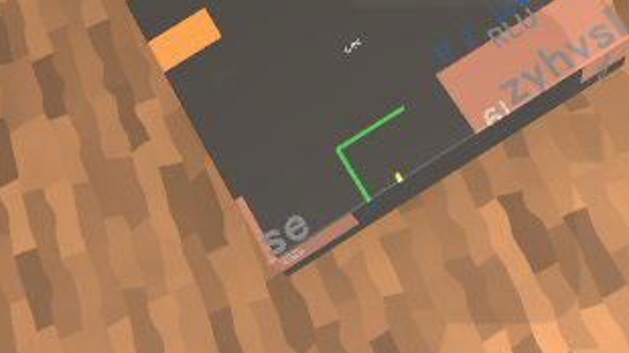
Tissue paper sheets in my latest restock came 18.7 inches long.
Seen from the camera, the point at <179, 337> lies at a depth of 14.2 inches.
